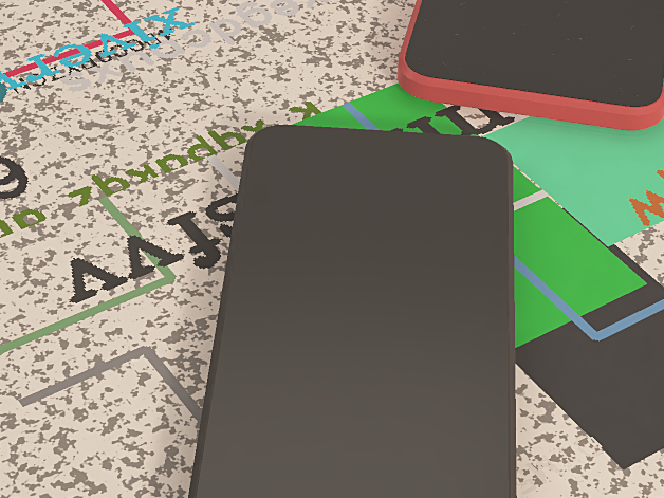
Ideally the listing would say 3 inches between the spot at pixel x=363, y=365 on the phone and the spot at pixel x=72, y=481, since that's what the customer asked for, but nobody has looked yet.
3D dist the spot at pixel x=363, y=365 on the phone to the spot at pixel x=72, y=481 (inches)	2.8
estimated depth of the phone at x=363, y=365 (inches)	16.4
